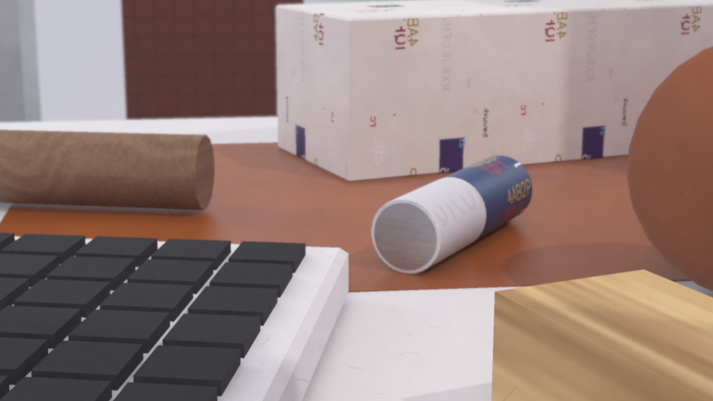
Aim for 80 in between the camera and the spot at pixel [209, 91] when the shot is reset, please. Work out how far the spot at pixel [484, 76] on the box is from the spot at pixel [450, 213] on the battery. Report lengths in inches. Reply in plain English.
Measured in 3D, the distance from the spot at pixel [484, 76] on the box to the spot at pixel [450, 213] on the battery is 5.4 in.
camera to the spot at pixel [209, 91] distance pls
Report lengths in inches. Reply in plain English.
Measured from the camera, the spot at pixel [209, 91] is 76.5 in away.
